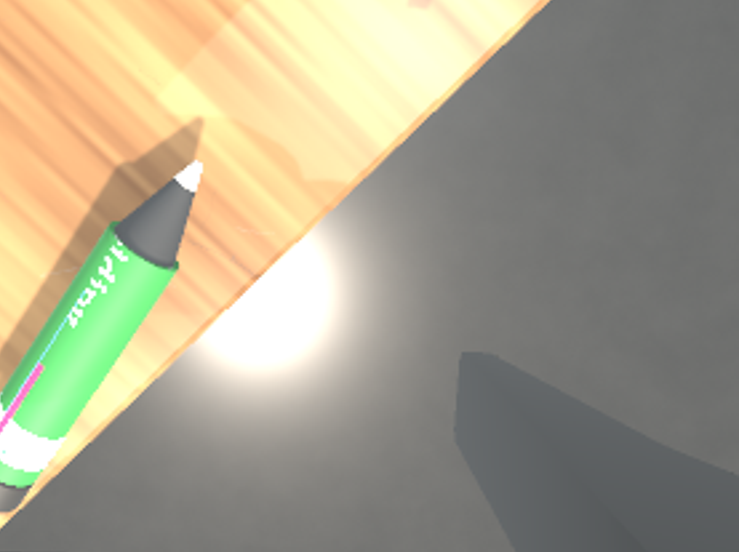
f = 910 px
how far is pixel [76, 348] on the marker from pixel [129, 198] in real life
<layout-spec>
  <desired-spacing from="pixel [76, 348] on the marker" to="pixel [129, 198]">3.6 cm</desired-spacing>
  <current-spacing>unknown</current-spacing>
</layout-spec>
about 3.5 cm
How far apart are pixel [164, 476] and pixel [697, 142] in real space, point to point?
about 76.2 cm
